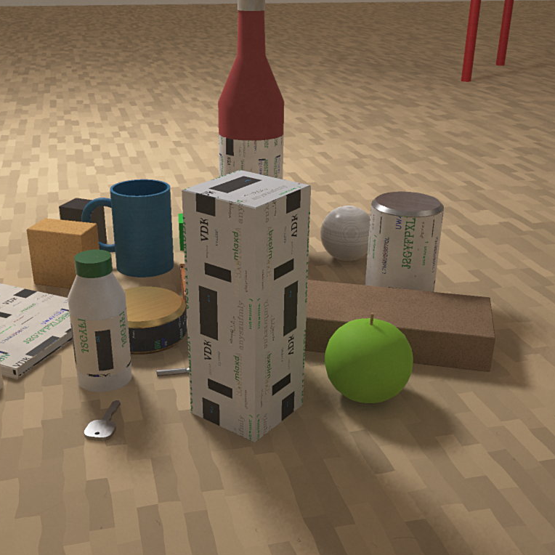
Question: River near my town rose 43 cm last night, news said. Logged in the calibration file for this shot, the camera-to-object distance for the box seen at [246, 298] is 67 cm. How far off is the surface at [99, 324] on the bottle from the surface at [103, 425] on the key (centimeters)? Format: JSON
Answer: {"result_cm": 11}

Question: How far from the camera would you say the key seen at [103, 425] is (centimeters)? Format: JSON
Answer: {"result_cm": 74}

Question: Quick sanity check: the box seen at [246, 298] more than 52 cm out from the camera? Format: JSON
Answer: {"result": true}

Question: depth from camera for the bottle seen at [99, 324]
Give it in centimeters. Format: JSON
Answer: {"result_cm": 77}

